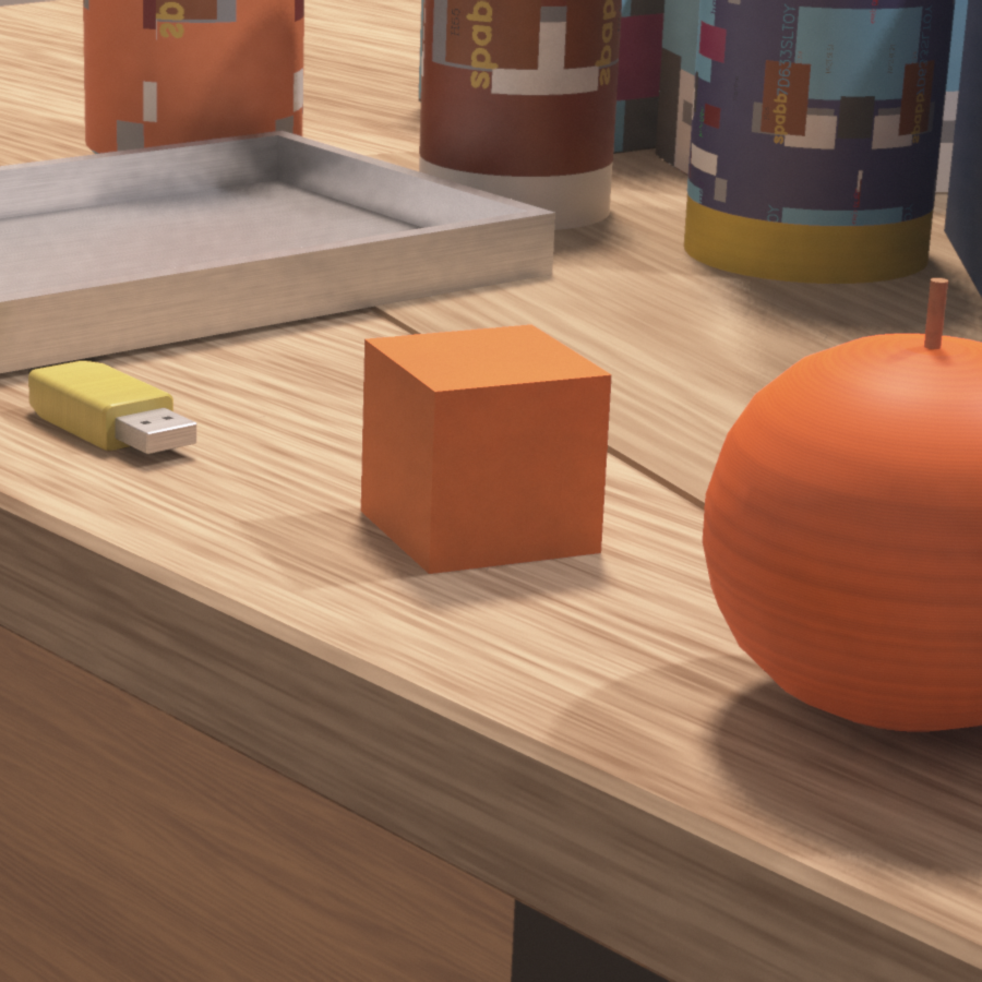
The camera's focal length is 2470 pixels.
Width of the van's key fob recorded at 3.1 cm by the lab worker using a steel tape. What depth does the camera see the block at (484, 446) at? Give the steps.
True span ≈ 4.7 cm
Opposite edges: (362, 448), (607, 448)
Span in the image = 607 - 362 = 245 px
Distance = focal length * true span / span in the image = 2470 * 4.7 / 245 = 47.4 cm
